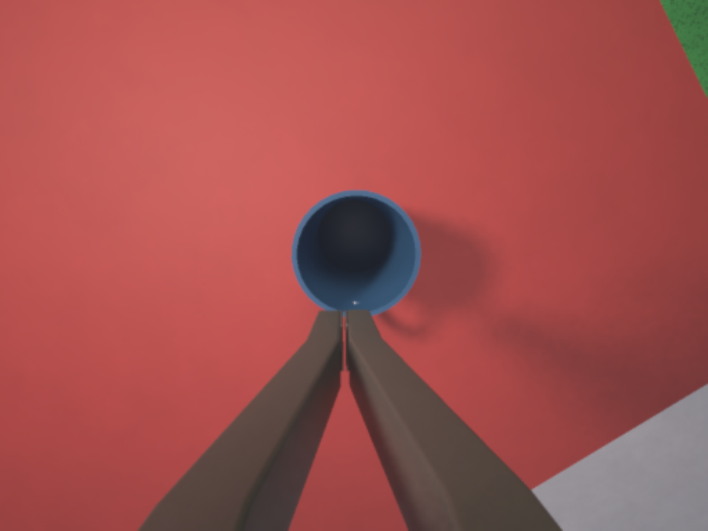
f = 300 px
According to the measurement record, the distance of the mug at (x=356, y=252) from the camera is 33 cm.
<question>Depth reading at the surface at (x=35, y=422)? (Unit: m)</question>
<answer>0.374 metres.</answer>
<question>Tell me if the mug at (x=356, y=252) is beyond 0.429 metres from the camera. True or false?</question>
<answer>False.</answer>
